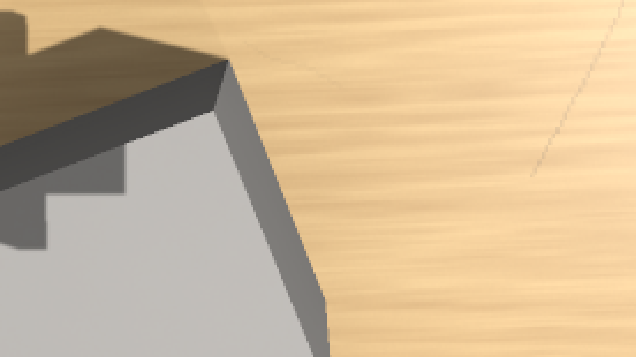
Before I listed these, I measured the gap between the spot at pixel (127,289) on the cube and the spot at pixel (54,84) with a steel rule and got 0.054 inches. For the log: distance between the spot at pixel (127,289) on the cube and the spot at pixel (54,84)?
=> It looks closer to 2.5 inches, so I'd double-check that 0.054 inches.
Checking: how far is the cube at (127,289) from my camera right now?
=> Around 8.2 inches
